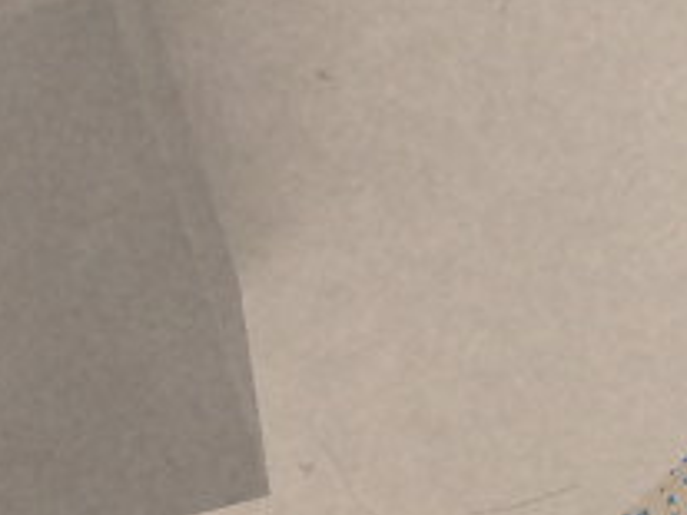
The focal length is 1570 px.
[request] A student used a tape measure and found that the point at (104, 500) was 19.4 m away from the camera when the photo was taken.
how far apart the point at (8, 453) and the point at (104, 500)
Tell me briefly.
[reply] About 1.4 cm, straight-line.
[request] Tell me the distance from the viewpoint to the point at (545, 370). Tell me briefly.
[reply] Estimated at 26.8 cm.
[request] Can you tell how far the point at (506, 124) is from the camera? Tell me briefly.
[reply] 25.1 cm or so.
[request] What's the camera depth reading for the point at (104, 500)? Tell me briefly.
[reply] 19.4 m can't be right. It looks like about 19.4 cm.
